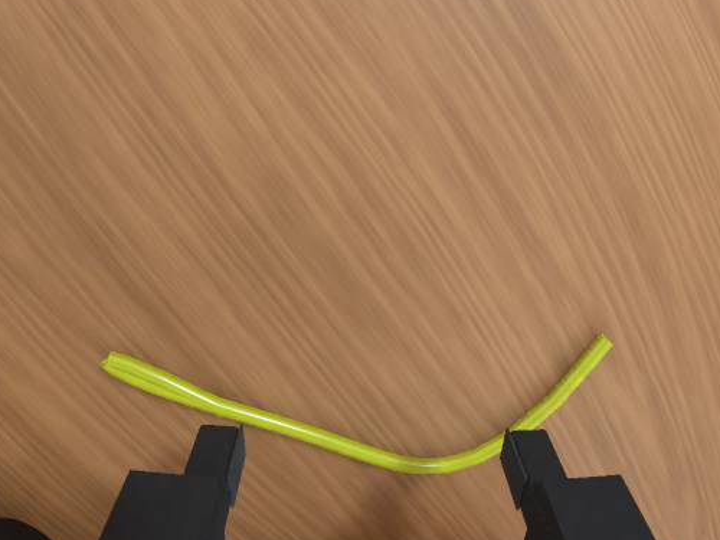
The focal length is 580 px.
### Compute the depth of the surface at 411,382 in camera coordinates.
214 mm

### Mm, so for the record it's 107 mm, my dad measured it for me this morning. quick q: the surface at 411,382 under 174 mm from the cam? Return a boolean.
true

